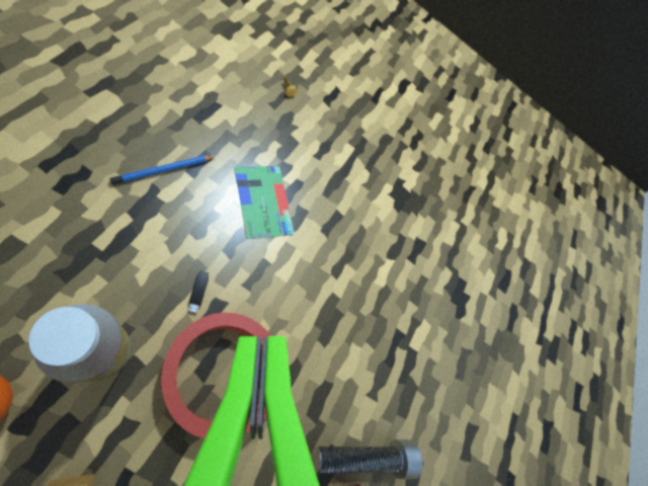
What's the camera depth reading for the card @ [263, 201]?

Approx. 37.7 cm

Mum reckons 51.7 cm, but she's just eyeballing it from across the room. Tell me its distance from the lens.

Approx. 37.7 cm

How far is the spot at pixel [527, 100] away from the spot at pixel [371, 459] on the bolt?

Approx. 66.2 cm

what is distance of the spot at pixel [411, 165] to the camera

Approx. 49 cm

